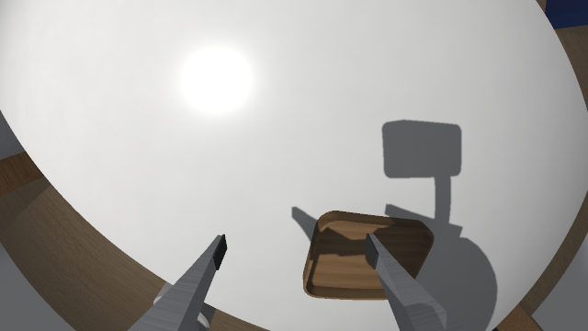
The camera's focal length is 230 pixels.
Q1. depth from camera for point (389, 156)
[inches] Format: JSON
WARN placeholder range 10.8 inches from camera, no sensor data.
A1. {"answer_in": 8}

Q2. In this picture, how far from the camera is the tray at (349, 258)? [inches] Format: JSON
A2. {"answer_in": 9.1}

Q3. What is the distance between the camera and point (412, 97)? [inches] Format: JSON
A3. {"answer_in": 7.4}

